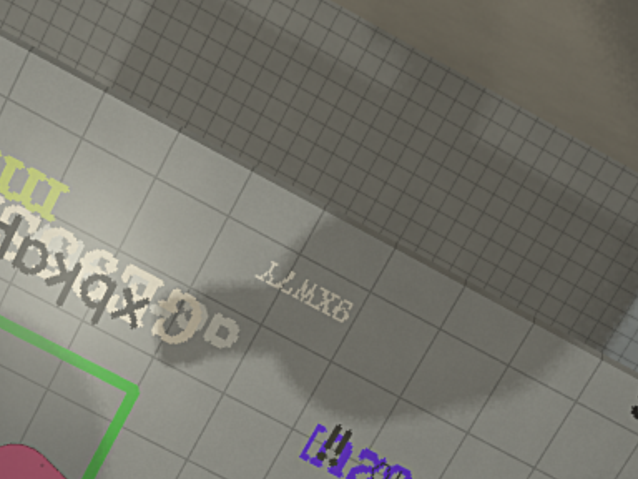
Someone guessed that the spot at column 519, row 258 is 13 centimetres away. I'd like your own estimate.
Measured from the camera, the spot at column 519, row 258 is 126 centimetres away.
